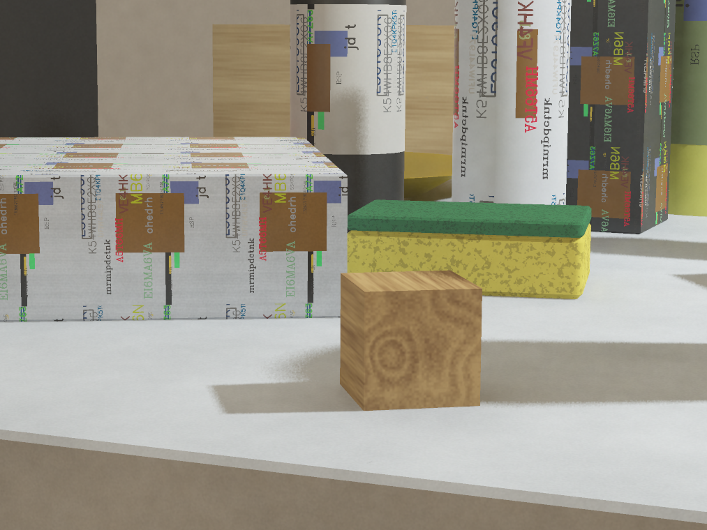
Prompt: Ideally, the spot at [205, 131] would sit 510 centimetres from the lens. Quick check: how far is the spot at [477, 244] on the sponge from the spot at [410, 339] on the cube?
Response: 19 centimetres

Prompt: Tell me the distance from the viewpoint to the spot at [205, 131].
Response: 414 centimetres

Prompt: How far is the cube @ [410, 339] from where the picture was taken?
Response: 42 centimetres

